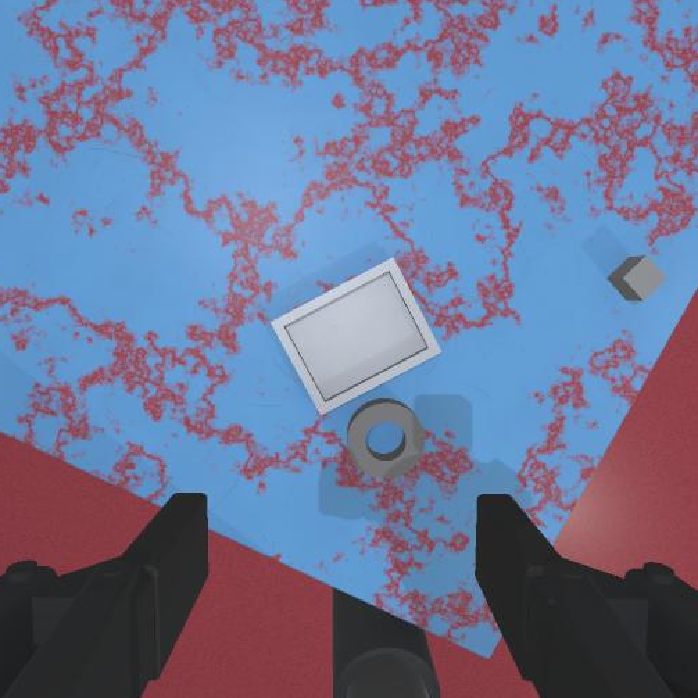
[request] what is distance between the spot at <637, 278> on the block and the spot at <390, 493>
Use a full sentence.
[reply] The Euclidean distance from the spot at <637, 278> on the block to the spot at <390, 493> measures 25.8 centimetres.
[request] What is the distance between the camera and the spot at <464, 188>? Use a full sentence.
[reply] The camera sees the spot at <464, 188> at a depth of 42.3 centimetres.
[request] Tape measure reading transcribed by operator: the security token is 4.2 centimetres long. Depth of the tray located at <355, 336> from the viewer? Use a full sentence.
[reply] The range from the camera to the tray located at <355, 336> is 43.1 centimetres.
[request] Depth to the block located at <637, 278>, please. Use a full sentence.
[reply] The camera depth at the block located at <637, 278> is 41.1 centimetres.
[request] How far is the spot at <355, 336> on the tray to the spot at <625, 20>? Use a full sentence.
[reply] From the spot at <355, 336> on the tray to the spot at <625, 20> it is 32.1 centimetres.
